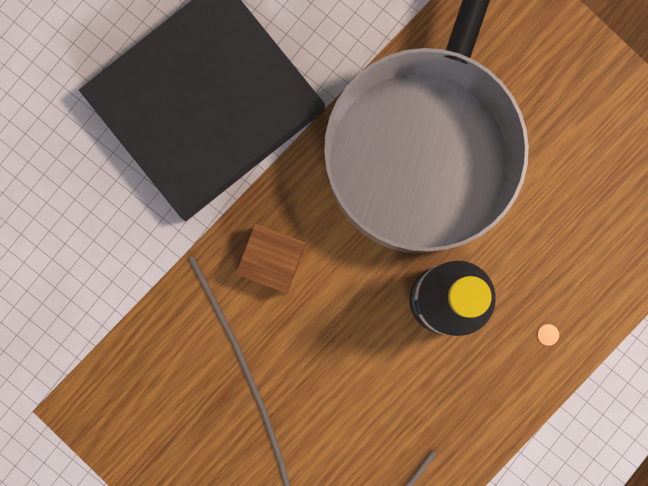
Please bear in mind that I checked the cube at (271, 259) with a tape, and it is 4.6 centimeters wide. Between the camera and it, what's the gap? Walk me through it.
Physical span: about 4.6 cm (from the question)
Edge pixels: (245, 248), (296, 268)
Span in the image = sqrt((296 - 245)^2 + (268 - 248)^2) = 55 px
Focal length: about 1360 px
Distance = focal length * physical span / span in the image = 1360 * 4.6 / 55 = 113.7 cm
